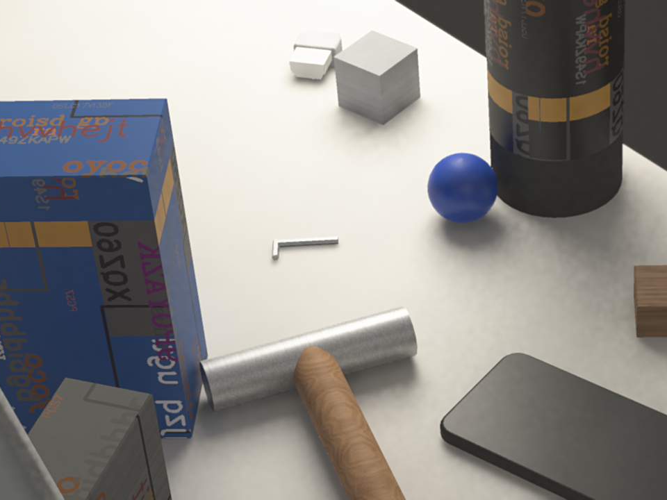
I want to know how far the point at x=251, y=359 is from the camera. 102.2 cm
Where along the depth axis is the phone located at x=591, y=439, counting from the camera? 98.3 cm
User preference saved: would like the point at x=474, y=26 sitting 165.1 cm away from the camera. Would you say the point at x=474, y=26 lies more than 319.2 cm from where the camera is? no
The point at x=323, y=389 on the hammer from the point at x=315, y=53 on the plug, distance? 32.3 cm
